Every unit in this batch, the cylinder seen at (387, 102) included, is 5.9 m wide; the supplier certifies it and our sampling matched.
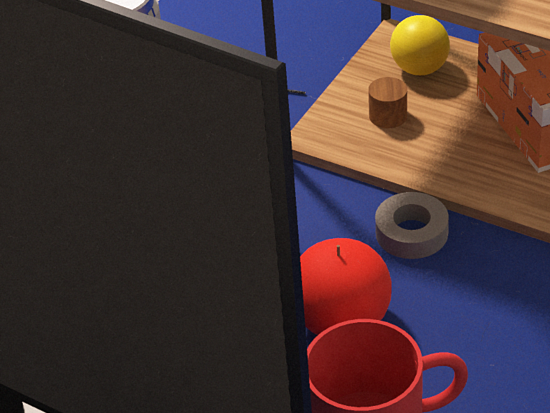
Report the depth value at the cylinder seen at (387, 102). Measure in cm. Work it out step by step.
5.9 m can't be right, so I'll go by the picture.
Real span ≈ 3.5 cm
Endpoints: (368, 102), (407, 102)
Span in pixels = 407 − 368 = 39 px
Focal length ≈ 1460 px
Depth = focal length × real span ÷ span in pixels = 1460 × 3.5 ÷ 39 = 131.0 cm
